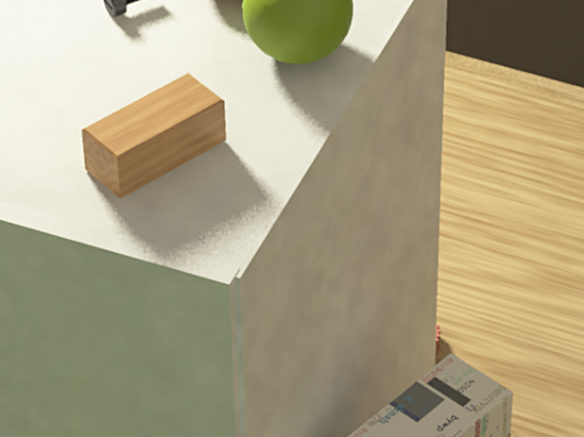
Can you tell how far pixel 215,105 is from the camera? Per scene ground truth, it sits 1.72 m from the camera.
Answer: 1.72 m
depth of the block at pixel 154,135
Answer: Approx. 1.7 m
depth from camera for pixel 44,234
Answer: Approx. 1.69 m
